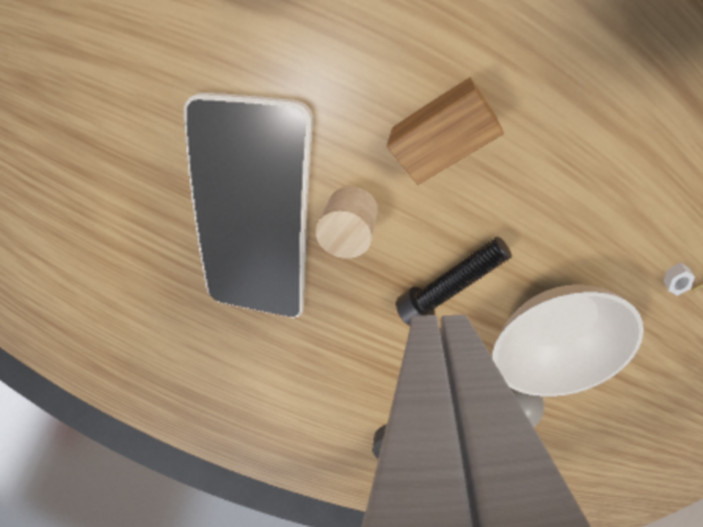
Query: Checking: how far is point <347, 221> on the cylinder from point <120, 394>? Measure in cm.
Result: ~45.1 cm
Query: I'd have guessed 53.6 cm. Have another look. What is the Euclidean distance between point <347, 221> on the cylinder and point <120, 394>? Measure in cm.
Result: ~45.1 cm
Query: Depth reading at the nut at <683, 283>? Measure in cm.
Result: ~21.5 cm
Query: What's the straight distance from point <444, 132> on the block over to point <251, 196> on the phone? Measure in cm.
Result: ~12.1 cm
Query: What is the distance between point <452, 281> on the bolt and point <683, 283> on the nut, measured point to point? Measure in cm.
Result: ~17.2 cm
